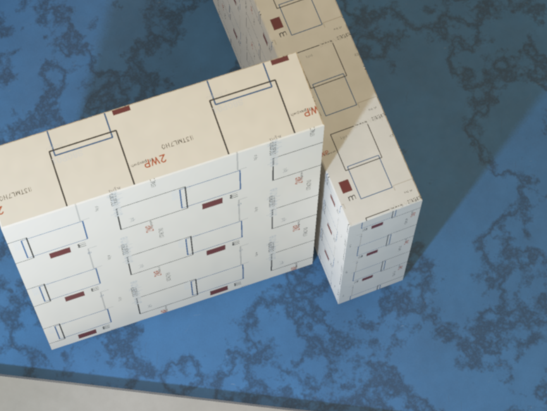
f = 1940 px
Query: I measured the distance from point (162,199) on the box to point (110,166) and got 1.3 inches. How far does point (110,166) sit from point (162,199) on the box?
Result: 1.3 inches
